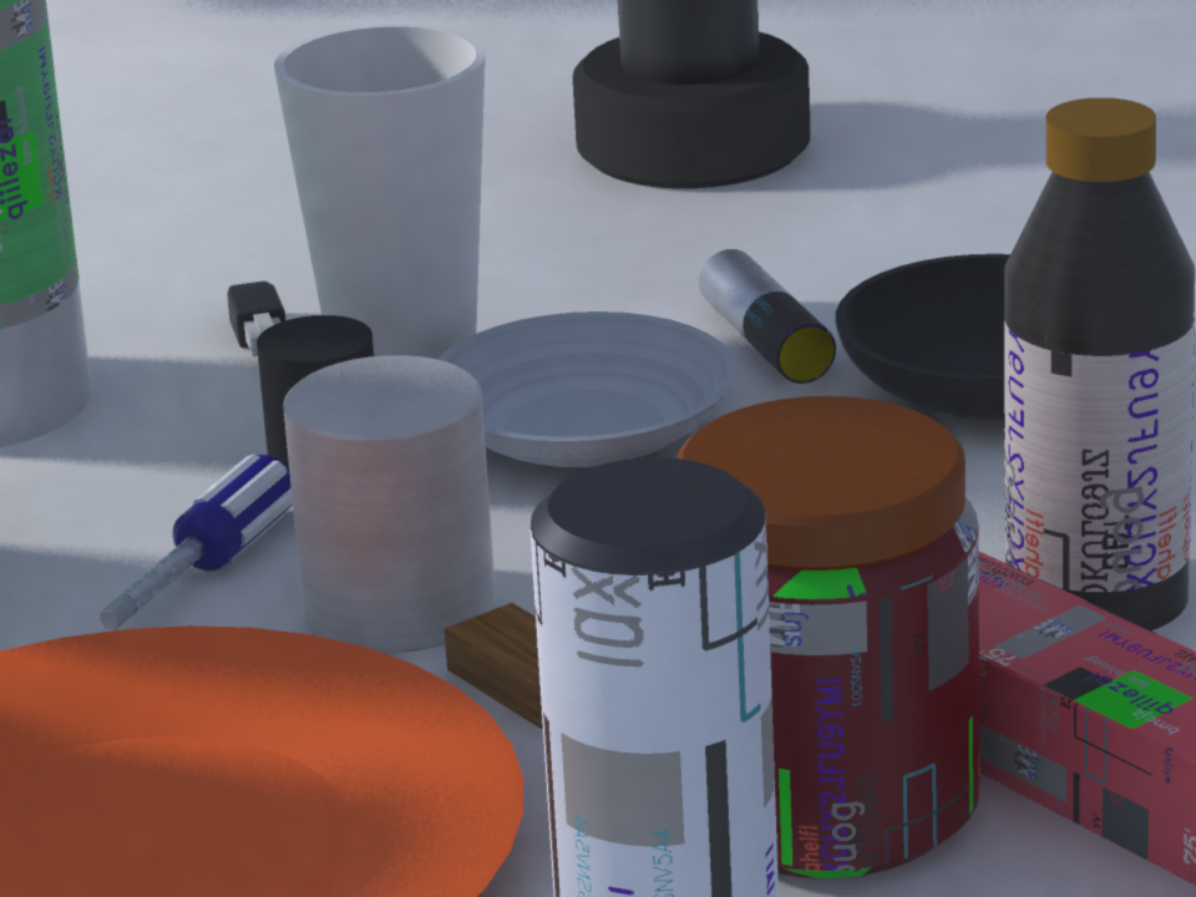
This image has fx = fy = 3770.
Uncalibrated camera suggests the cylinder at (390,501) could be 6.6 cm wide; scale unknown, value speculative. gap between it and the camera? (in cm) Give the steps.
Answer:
Physical size ≈ 5.4 cm
Opposite edges: (294, 512), (487, 496)
Apparent size = sqrt((487 - 294)^2 + (512 - 496)^2) = 194 px
Depth = focal length * physical size / apparent size = 3770 * 5.4 / 194 = 104.9 cm
